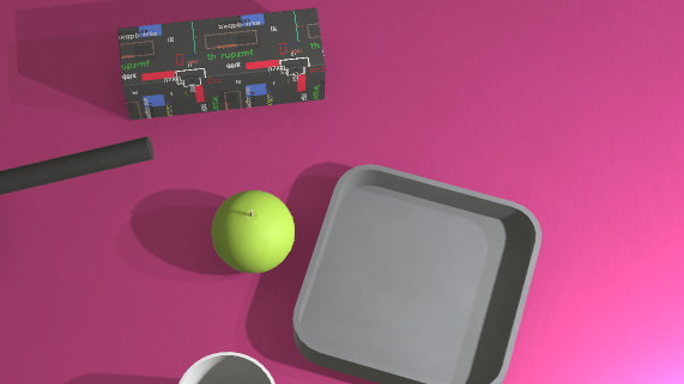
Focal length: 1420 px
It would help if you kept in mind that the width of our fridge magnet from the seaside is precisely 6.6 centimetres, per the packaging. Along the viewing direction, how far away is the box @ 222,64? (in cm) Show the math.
Physical size ≈ 9.3 cm
Edge pixels: (217, 19), (227, 109)
Size in the image = √((227 − 217)² + (109 − 19)²) = 91 px
Distance from the camera = focal length × physical size / size in the image = 1420 × 9.3 / 91 = 145.1 cm
